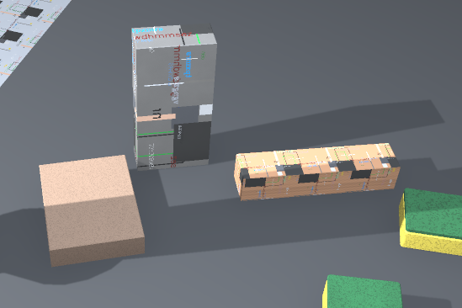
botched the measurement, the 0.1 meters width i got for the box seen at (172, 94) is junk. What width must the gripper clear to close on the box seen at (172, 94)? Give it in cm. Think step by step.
Distance ≈ 83.7 cm
Edges: (133, 97), (212, 96)
Size in pixels = √((212 − 133)² + (97 − 96)²) = 79 px
Focal length ≈ 760 px
True size = distance × size in pixels / focal length = 83.7 × 79 / 760 = 8.7 cm
